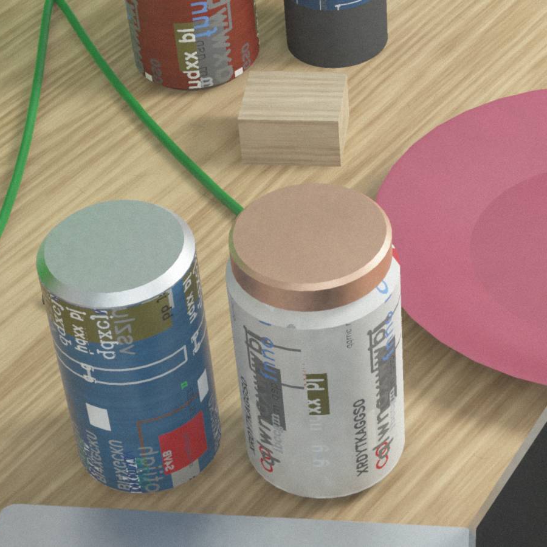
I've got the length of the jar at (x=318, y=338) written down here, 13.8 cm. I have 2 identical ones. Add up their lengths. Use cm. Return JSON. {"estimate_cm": 27.6}
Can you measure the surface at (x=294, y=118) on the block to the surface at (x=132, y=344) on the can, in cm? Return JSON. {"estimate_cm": 25}
